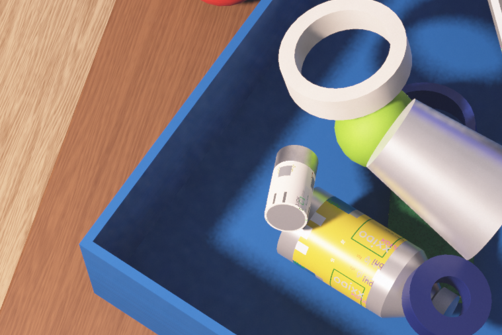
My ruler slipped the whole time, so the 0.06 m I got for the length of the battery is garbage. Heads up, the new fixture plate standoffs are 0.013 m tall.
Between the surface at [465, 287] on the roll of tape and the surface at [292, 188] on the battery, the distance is 0.15 m.
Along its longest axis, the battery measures 0.07 m.
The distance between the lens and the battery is 1.73 m.
